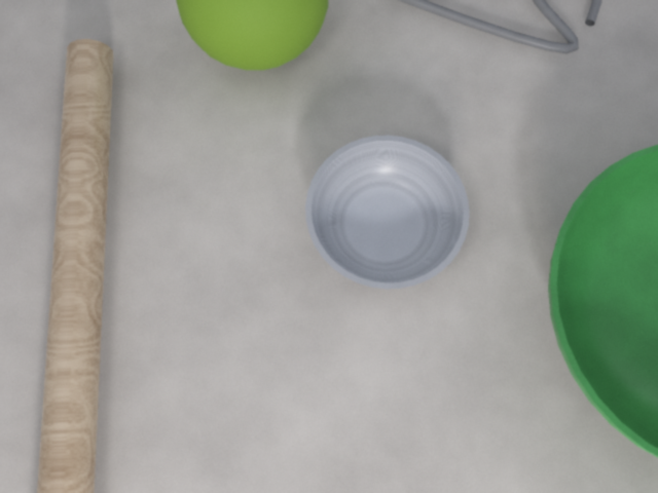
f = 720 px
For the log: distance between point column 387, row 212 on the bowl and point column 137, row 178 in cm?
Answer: Approximately 13.8 centimetres.
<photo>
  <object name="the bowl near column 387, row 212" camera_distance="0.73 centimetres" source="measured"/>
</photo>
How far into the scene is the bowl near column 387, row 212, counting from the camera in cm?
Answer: Roughly 38.2 centimetres. The 0.73 centimetres figure must have the wrong number or unit.
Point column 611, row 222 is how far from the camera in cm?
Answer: Maybe 37.1 centimetres.
